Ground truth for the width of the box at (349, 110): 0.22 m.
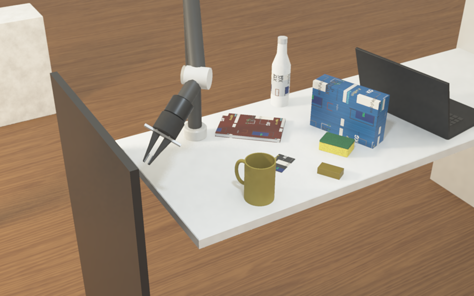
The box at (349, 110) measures 0.22 m across.
